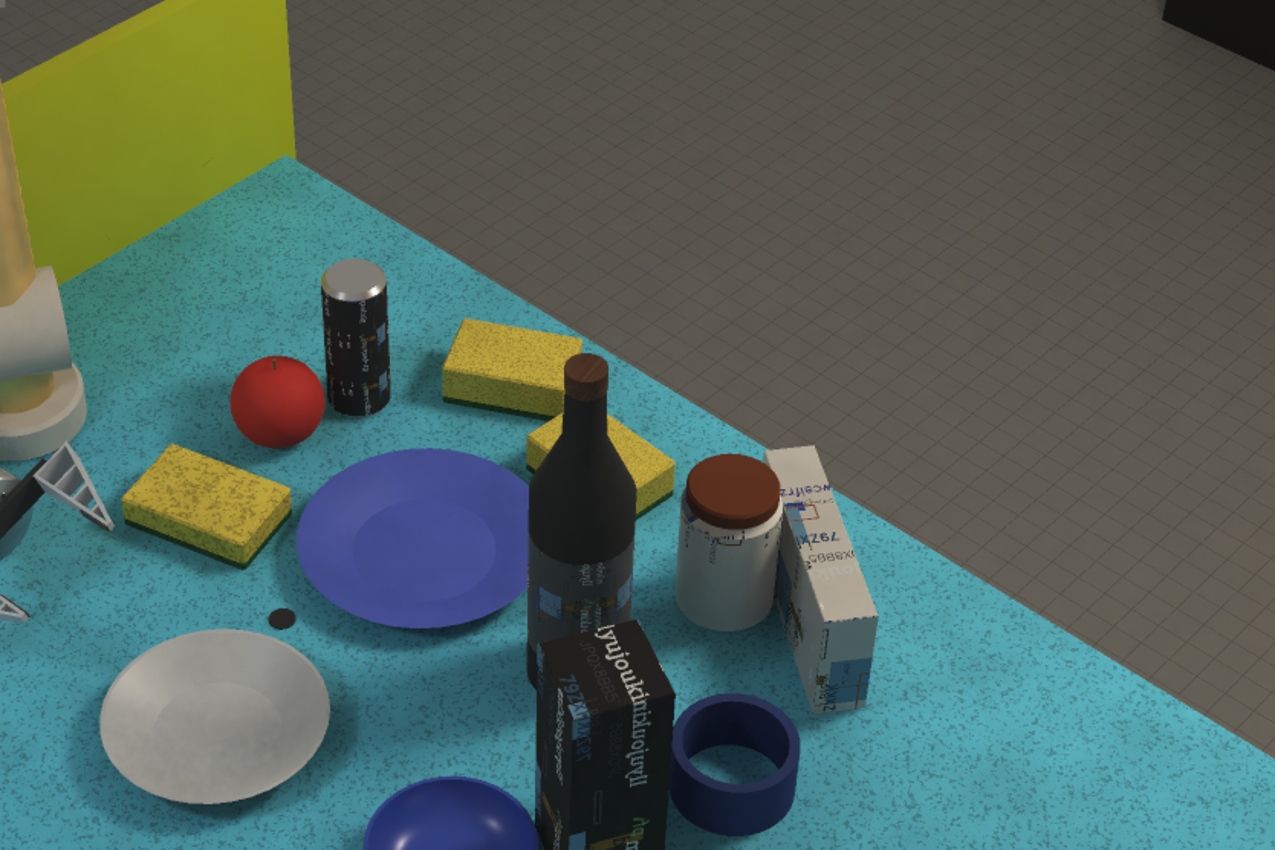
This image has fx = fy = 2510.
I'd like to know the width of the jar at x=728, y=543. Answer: 0.07 m.
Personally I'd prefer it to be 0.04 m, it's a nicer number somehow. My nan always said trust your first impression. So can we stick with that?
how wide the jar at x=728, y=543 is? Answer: 0.07 m.
